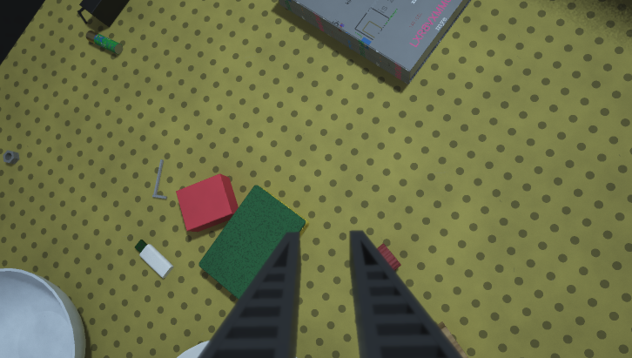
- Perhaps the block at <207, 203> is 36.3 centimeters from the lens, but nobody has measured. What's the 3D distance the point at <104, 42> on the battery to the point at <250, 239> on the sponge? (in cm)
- roughly 33.1 centimeters
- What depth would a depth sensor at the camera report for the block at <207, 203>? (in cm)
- roughly 44.5 centimeters
